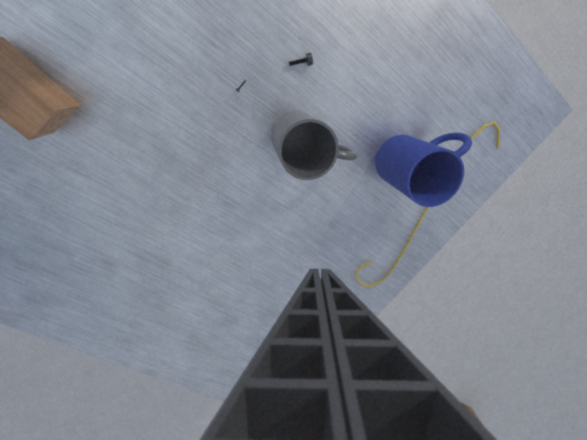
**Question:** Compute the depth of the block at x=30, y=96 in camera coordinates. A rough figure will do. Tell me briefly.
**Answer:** Somewhere near 33 cm.

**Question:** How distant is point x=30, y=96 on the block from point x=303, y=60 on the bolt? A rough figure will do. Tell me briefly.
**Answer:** It comes to 29 cm.

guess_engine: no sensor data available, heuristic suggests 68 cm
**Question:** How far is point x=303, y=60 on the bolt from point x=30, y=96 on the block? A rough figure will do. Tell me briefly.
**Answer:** Just about 29 cm.

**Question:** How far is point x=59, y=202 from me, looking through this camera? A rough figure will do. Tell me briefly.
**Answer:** About 43 cm from the camera.

